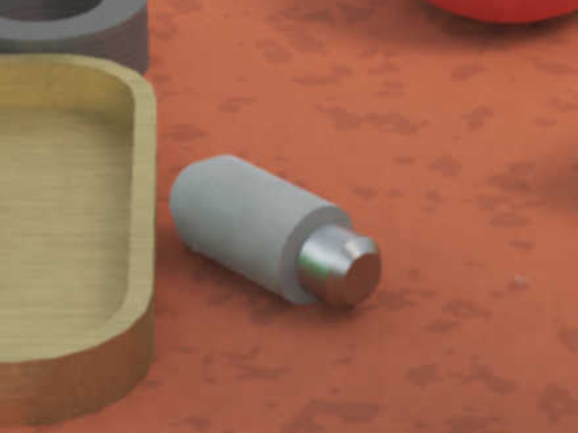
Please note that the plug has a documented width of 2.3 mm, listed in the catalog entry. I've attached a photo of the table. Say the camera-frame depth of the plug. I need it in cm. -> Roughly 57.1 centimeters from the viewpoint.
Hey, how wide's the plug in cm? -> I think there's been a mix-up: it looks like 2.3 centimeters, not 2.3 mm.
